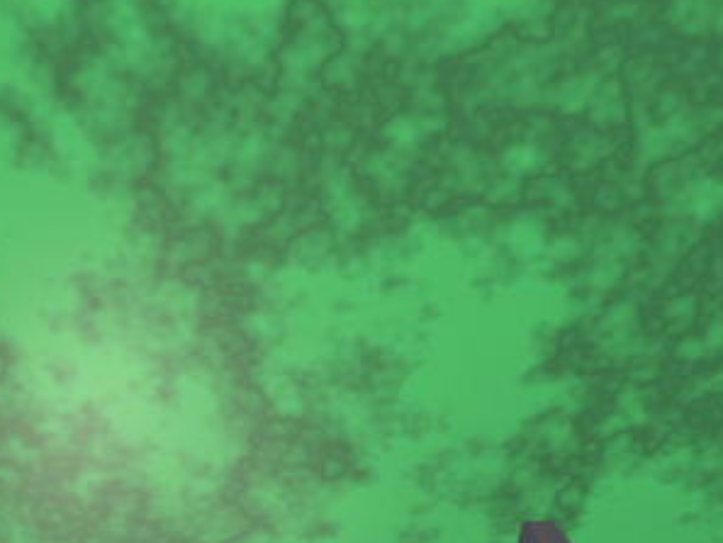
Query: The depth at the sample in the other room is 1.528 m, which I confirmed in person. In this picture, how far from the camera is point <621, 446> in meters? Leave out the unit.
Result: 0.25
